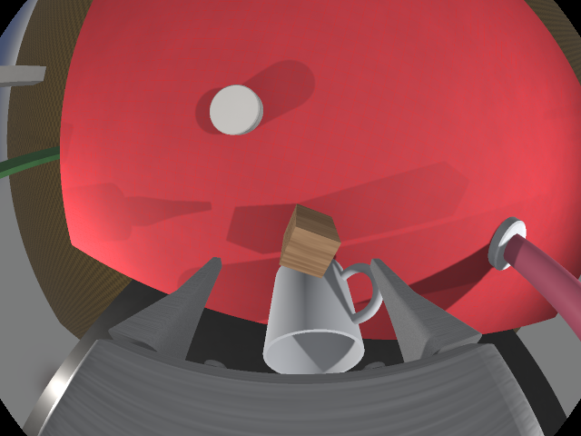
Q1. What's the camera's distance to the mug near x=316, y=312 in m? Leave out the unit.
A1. 0.152

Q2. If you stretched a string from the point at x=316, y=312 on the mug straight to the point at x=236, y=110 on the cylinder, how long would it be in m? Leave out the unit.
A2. 0.179

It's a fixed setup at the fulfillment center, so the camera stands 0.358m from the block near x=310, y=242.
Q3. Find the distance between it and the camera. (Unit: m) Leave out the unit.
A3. 0.358

